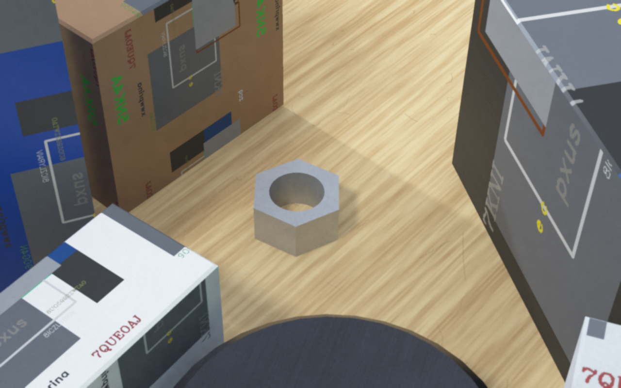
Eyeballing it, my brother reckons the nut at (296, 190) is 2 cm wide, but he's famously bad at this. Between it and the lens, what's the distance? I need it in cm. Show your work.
Physical span: about 2.5 cm
Opposite edges: (253, 207), (338, 207)
Span in the image = 338 - 253 = 85 px
Focal length: about 1060 px
Depth = focal length * physical span / span in the image = 1060 * 2.5 / 85 = 31.2 cm
